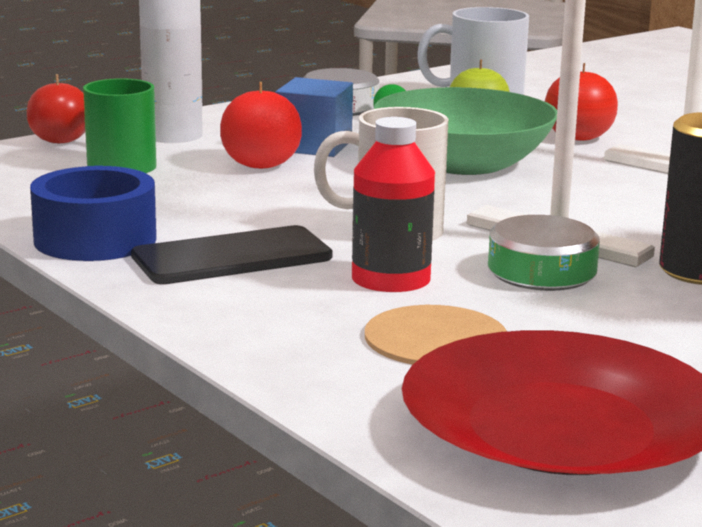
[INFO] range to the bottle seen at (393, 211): 1059 millimetres.
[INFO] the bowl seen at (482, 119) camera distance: 1455 millimetres.
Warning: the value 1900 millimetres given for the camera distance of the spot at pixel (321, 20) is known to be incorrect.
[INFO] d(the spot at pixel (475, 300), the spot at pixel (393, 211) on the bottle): 91 millimetres.
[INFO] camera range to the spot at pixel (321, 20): 5371 millimetres.
